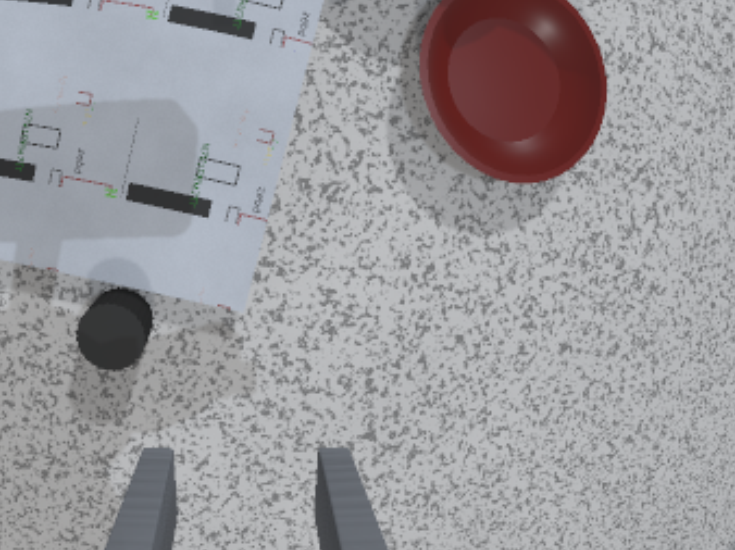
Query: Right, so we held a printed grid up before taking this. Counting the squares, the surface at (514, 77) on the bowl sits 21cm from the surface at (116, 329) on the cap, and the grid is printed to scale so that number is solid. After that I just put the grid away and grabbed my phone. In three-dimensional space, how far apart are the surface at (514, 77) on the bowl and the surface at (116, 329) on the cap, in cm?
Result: 21cm
